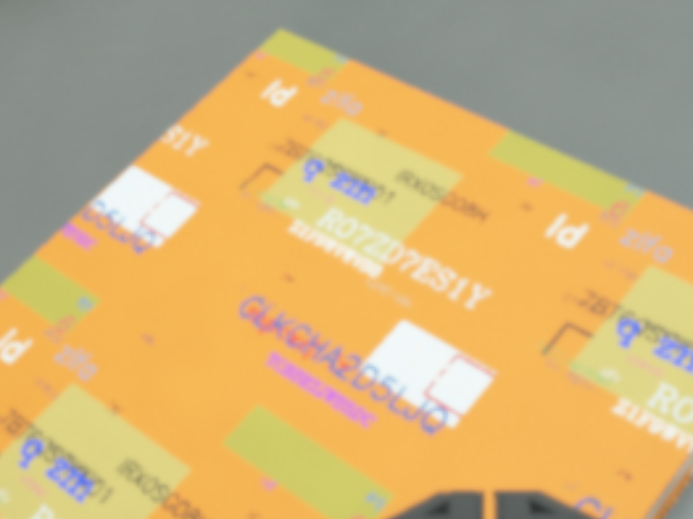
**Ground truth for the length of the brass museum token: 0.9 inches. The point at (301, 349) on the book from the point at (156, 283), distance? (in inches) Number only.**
1.7

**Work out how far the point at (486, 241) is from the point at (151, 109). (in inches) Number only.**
4.6

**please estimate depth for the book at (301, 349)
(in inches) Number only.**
10.6

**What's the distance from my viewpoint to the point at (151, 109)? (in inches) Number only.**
13.6

